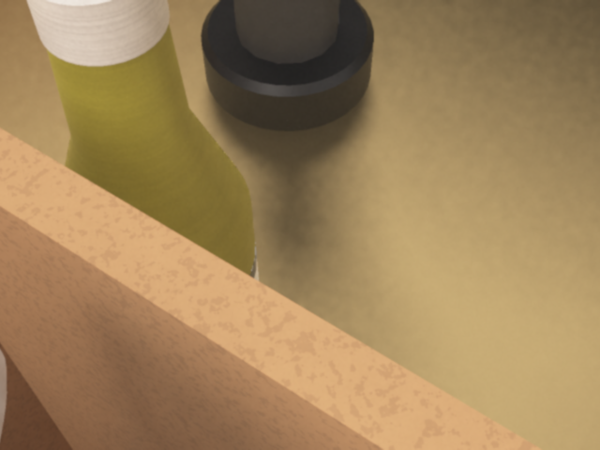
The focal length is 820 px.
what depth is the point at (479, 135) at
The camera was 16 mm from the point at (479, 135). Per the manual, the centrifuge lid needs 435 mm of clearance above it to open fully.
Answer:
About 450 mm, going by the photo. Is 16 mm a typo?
